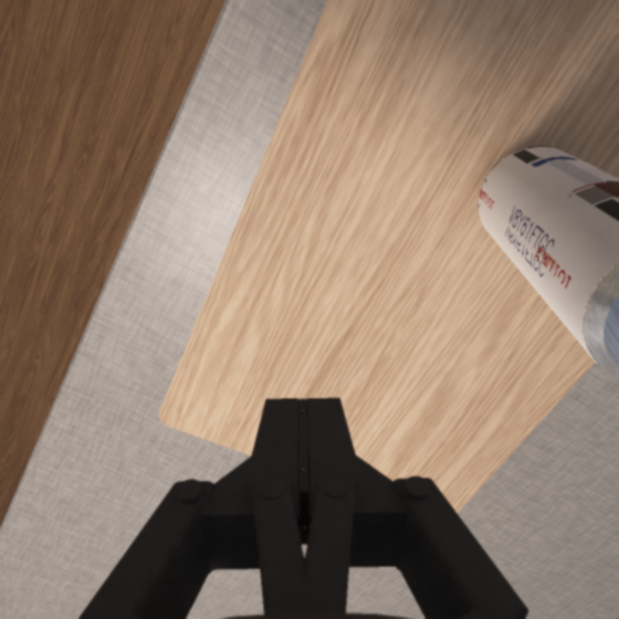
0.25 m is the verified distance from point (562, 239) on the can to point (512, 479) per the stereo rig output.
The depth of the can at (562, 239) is 0.176 m.
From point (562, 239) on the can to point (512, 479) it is 0.25 m.
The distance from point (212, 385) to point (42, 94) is 0.993 m.
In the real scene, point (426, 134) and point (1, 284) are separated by 1.303 m, point to point.
